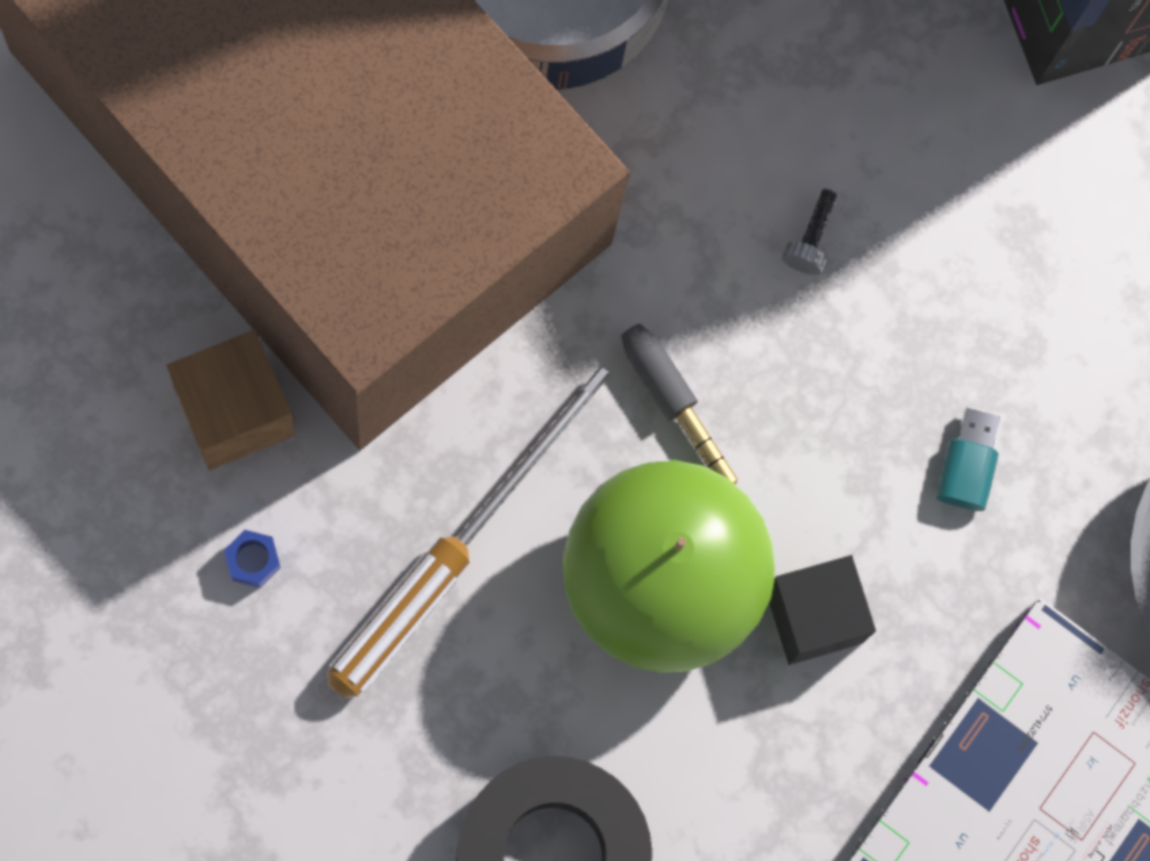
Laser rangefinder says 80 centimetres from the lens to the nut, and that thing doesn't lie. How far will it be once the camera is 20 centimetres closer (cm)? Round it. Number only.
60
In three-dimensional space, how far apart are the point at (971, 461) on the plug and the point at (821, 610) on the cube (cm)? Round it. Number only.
7
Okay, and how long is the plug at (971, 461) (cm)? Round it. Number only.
3
